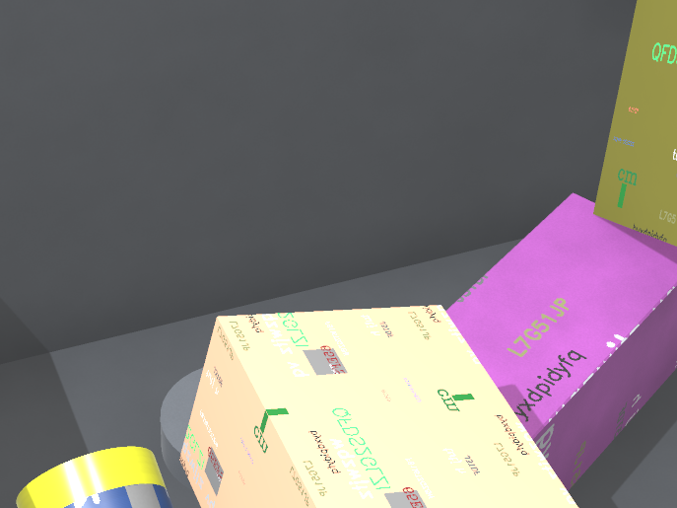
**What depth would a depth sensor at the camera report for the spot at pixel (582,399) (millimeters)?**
699

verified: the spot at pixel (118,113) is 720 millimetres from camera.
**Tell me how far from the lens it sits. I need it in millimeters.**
720

